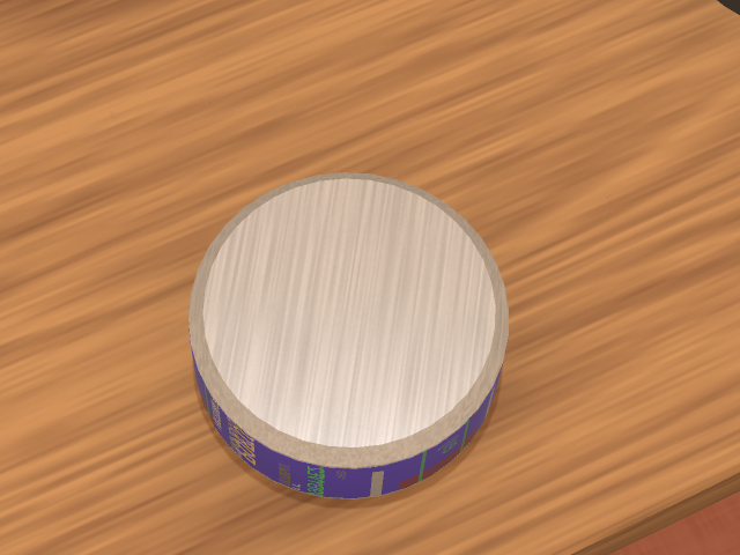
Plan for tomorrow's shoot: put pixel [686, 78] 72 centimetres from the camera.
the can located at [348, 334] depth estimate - 47.2 centimetres.
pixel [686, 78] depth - 54.8 centimetres.
